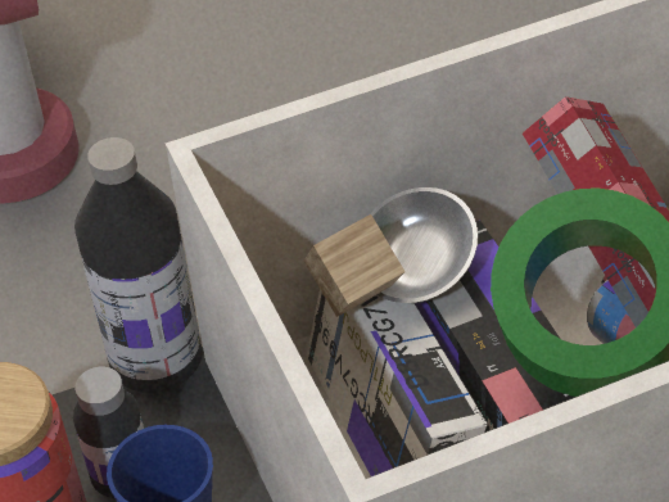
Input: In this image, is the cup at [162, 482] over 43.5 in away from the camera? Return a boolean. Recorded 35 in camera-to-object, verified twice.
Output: false
